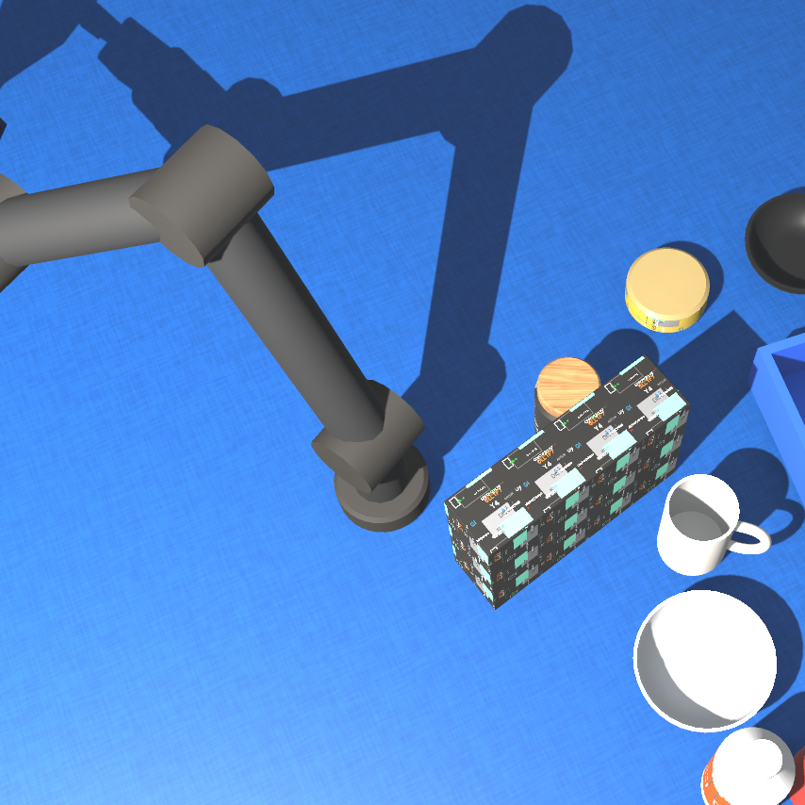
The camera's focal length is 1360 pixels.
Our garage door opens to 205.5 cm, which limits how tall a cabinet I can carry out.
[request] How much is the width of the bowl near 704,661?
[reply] about 12.8 cm
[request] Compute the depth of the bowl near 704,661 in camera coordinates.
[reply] about 125.8 cm
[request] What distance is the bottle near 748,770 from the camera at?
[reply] about 107.3 cm
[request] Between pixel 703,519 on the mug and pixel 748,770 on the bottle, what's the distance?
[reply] about 29.9 cm
